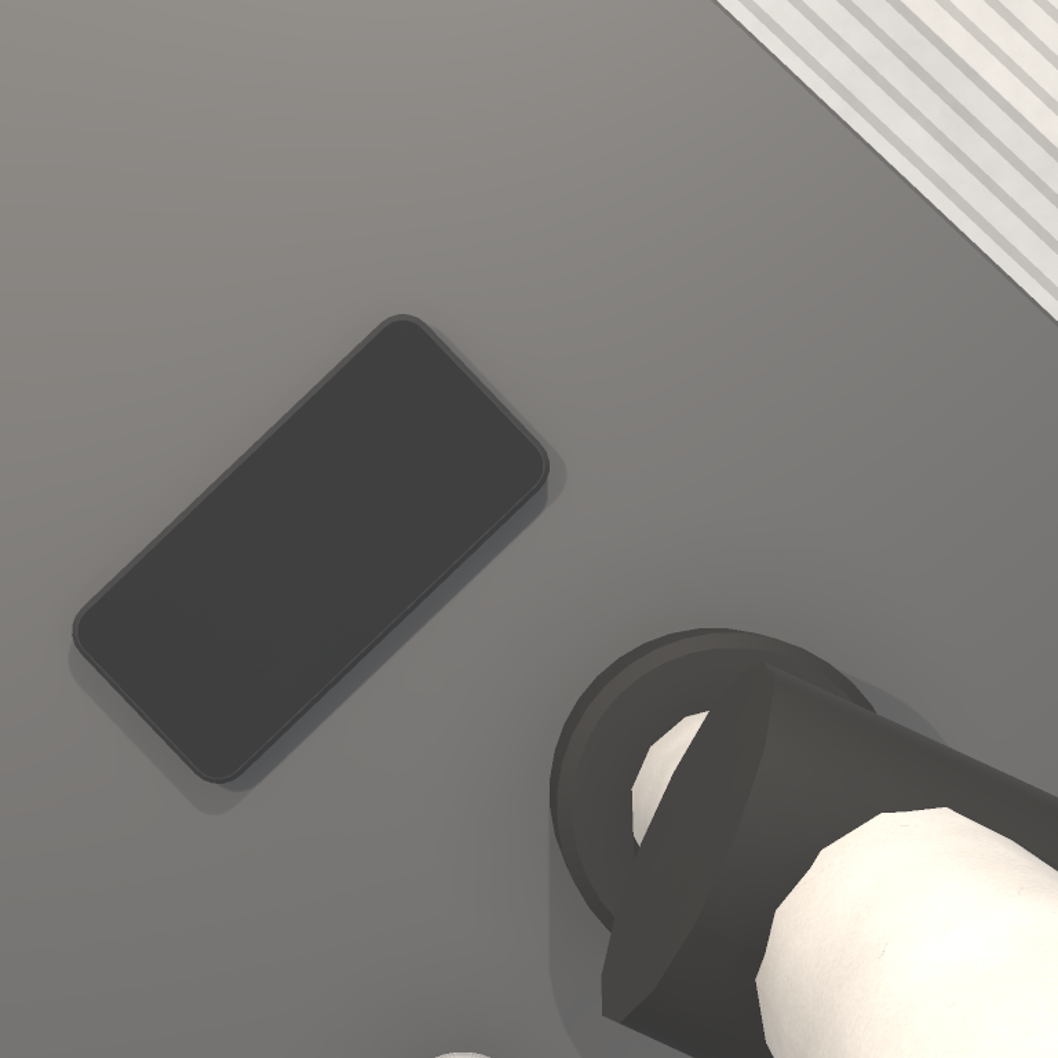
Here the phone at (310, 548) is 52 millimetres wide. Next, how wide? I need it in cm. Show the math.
Real size ~ 5.2 cm (given)
So the width is 5.2 cm.
